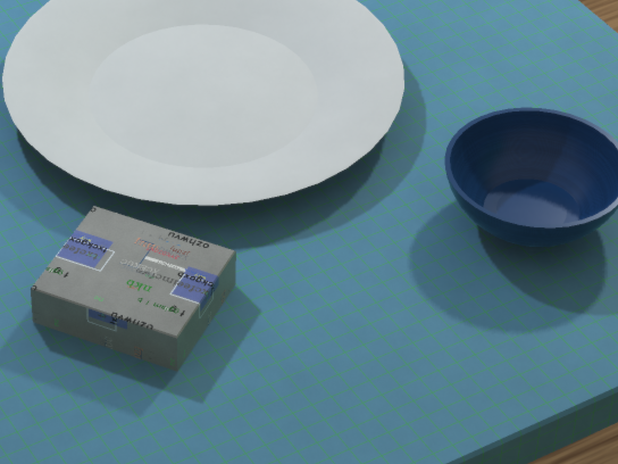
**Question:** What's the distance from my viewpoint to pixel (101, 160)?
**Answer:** 126.5 centimetres.

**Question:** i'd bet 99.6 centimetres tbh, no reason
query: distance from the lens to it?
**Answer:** 126.5 centimetres.

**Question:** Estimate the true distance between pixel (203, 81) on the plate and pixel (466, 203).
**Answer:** 21.2 centimetres.

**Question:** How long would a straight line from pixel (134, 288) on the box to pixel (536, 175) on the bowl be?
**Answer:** 26.3 centimetres.

